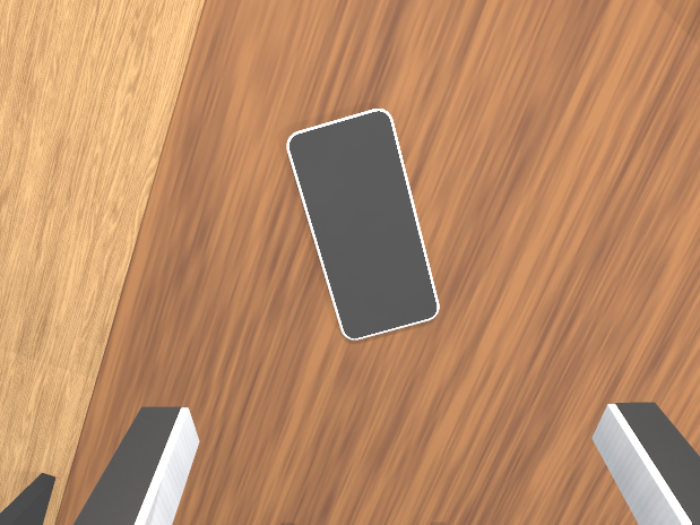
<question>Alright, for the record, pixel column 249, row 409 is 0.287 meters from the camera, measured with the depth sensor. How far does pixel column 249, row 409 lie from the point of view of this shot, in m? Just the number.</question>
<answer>0.287</answer>
